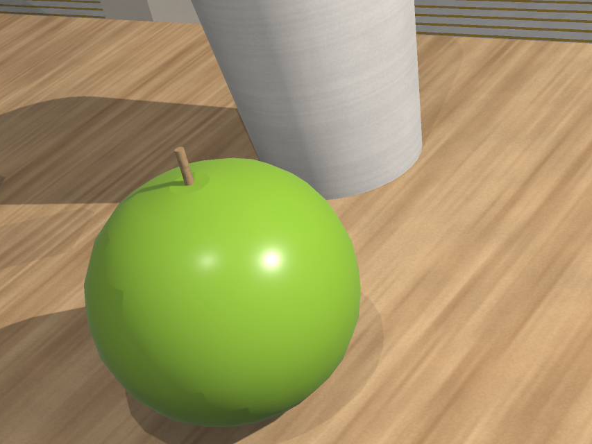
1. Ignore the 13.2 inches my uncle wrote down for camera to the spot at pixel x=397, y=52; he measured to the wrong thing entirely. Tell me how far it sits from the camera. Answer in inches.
roughly 16.5 inches
